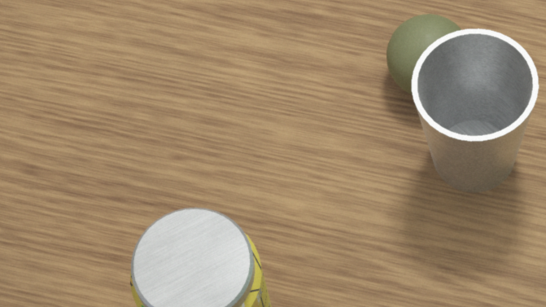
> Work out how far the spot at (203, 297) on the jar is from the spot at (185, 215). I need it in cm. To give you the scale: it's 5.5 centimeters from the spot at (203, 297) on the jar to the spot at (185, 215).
5.5 centimeters
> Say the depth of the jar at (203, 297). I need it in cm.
117.9 centimeters
